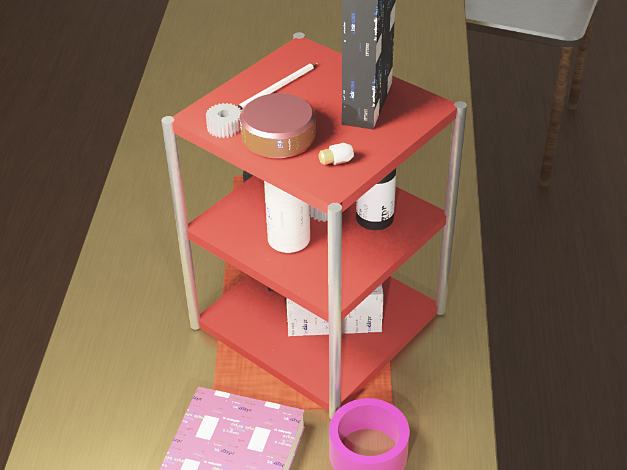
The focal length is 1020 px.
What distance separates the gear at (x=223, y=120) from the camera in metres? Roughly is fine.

Maybe 1.15 m.

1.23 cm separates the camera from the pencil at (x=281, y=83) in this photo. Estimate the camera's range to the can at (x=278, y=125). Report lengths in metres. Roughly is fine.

1.12 m or so.

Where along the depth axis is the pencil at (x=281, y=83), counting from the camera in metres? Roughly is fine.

It looks closer to 1.23 m, so I'd double-check that 1.23 cm.

